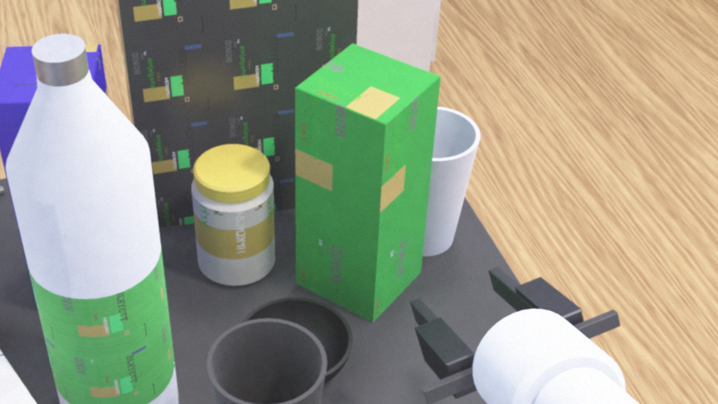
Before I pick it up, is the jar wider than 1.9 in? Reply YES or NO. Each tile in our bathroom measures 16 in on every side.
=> YES.
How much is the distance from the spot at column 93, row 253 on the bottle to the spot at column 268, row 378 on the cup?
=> About 6.7 in.
